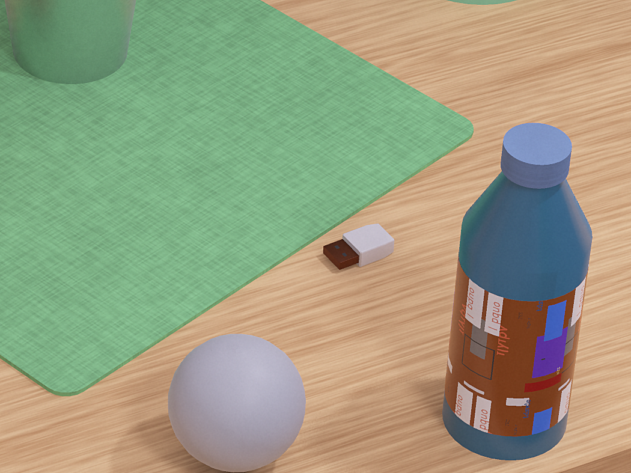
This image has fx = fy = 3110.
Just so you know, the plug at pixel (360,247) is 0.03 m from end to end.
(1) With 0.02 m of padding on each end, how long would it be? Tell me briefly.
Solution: That comes to 0.07 m.
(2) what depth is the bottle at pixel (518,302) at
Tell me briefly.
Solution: Depth: 1.22 m.
